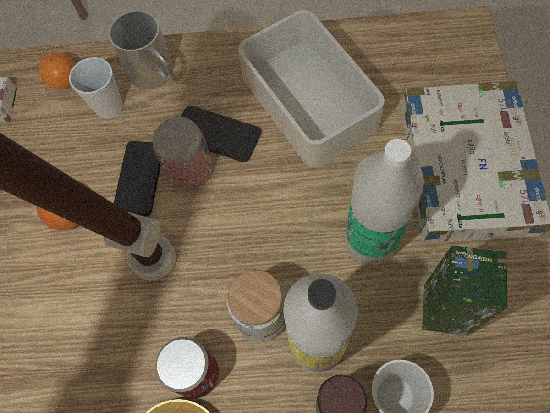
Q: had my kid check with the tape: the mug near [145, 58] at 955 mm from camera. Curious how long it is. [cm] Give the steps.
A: Depth = 95.5 cm (from the question)
Opposite edges: (125, 13), (160, 86)
Apparent size = sqrt((160 - 125)^2 + (86 - 13)^2) = 81 px
Focal length: about 570 px
True size = depth * apparent size / focal length = 95.5 * 81 / 570 = 13.6 cm
